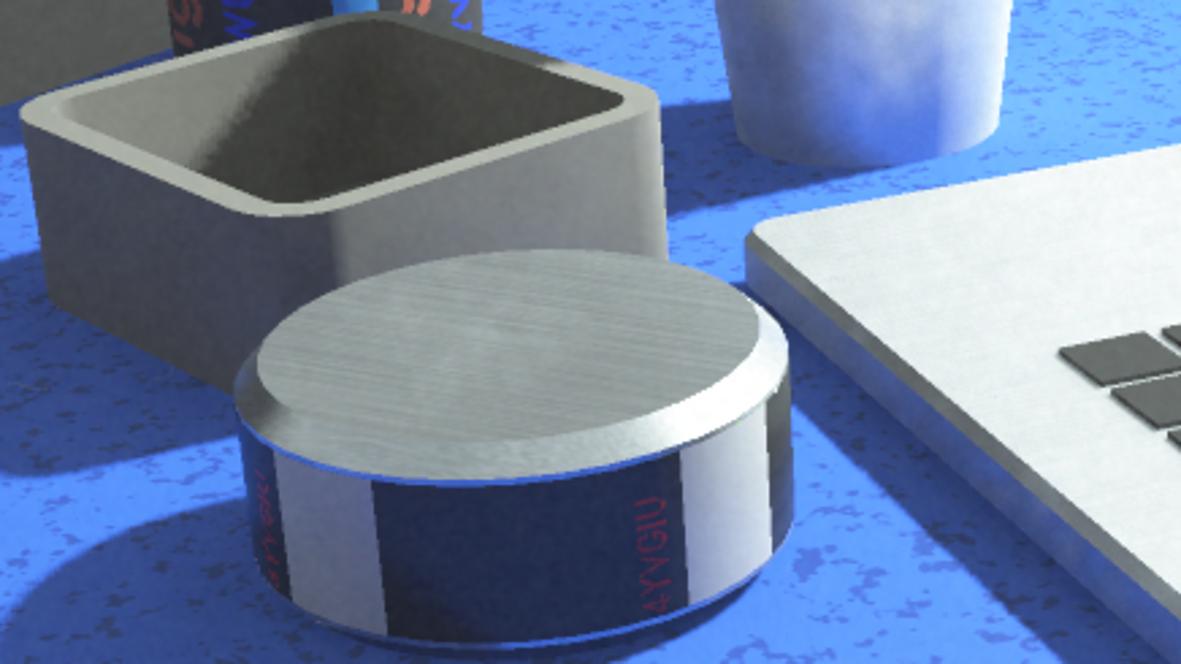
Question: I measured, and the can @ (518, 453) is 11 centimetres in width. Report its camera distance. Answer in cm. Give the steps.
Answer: True size ≈ 11.0 cm (your figure)
Edge pixels: (246, 474), (791, 435)
Size in pixels = √((791 − 246)² + (474 − 435)²) = 546 px
Focal length ≈ 3020 px
Depth = focal length × true size / size in pixels = 3020 × 11.0 / 546 = 60.8 cm
